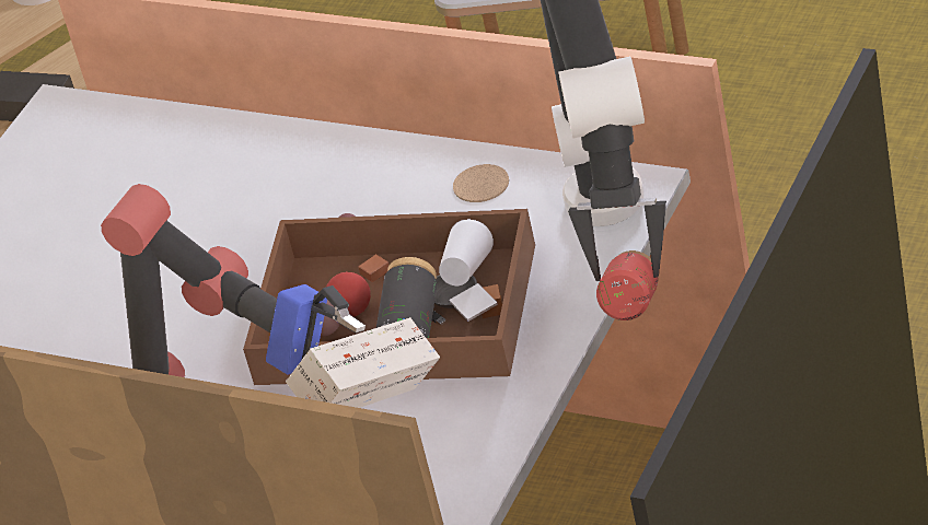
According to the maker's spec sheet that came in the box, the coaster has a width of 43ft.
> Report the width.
It looks closer to 0.3ft, so I'd double-check that 43ft.
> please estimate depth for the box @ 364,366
14.3ft
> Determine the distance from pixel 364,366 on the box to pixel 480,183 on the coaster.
2.5ft
